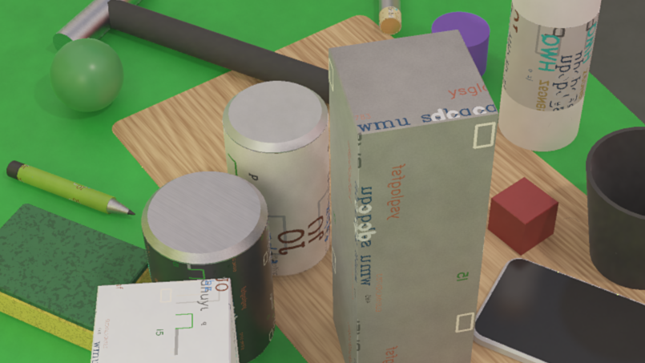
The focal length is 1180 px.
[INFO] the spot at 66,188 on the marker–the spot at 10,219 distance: 6 centimeters
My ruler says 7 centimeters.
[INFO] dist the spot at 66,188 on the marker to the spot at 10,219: 7 centimeters
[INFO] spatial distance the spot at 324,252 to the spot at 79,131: 28 centimeters
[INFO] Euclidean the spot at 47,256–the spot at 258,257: 20 centimeters
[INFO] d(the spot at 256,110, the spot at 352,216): 17 centimeters
